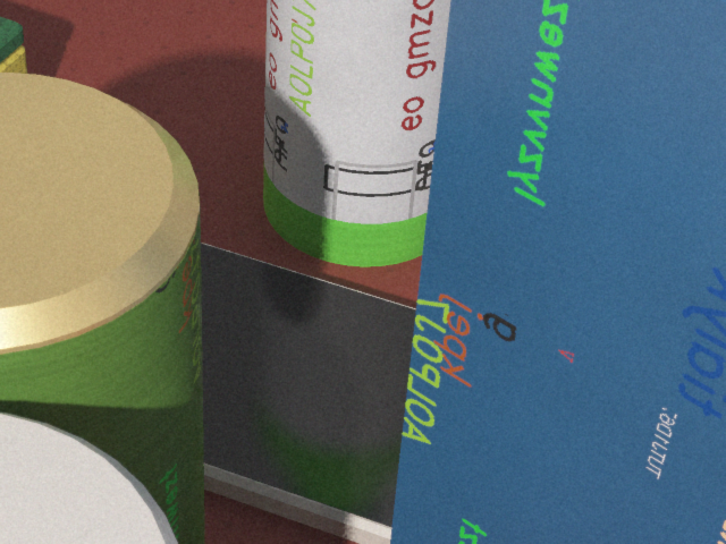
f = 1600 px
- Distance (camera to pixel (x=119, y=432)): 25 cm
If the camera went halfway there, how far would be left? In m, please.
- 0.125 m
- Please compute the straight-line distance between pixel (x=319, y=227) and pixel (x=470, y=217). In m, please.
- 0.168 m
